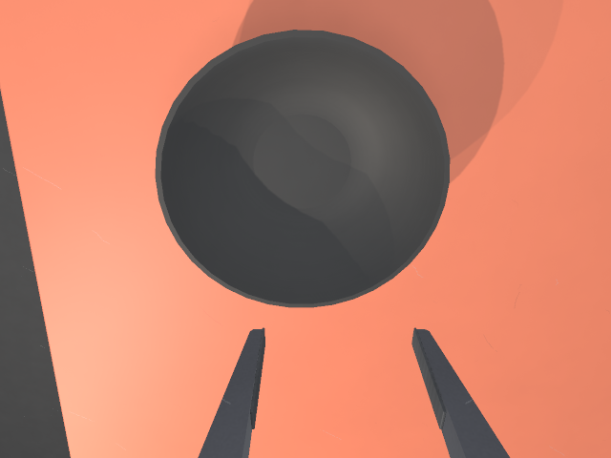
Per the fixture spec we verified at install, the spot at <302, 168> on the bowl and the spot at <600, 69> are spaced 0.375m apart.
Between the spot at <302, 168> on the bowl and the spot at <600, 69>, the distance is 0.375m.
